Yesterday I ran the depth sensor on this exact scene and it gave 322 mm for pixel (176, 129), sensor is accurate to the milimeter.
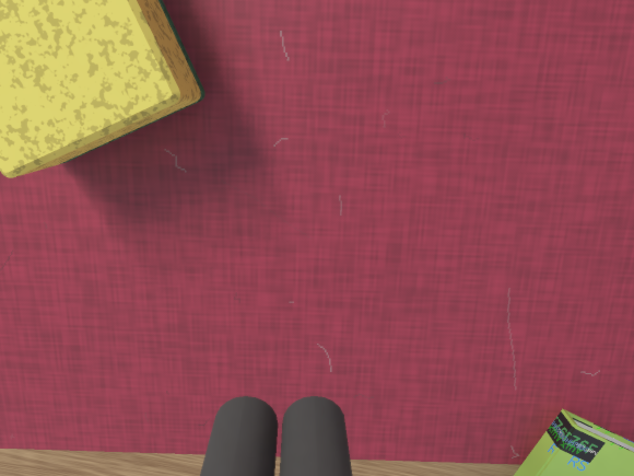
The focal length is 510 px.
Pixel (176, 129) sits 322 mm from the camera.
